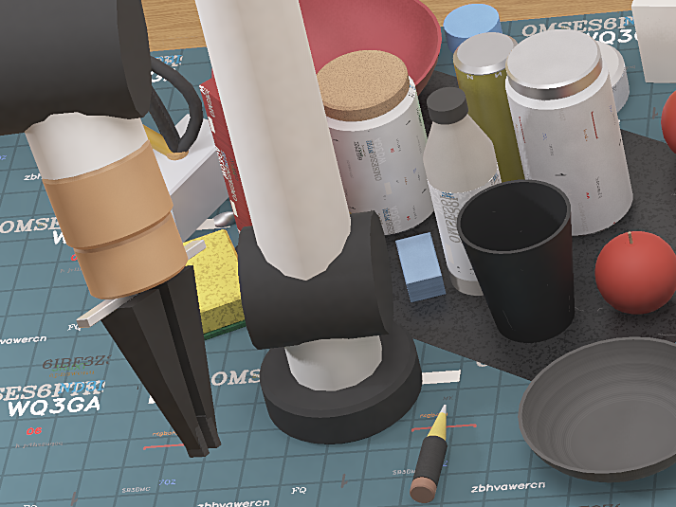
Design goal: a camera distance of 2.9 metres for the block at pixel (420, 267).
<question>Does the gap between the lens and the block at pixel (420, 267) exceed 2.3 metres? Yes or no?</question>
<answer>yes</answer>
